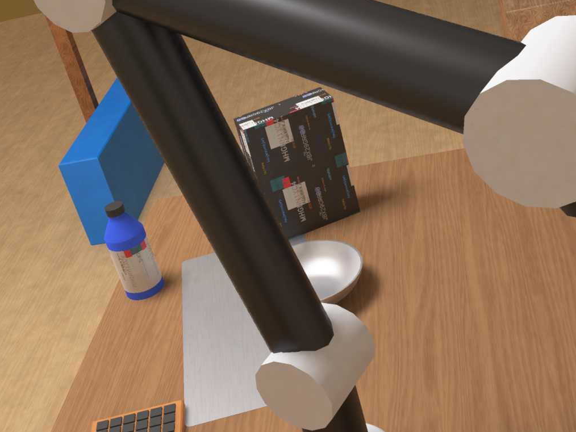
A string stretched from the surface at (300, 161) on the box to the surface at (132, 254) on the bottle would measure 0.315 m.
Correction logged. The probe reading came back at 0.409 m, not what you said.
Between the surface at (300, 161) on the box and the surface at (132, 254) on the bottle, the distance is 0.409 m.
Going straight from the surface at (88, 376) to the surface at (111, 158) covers 2.226 m.
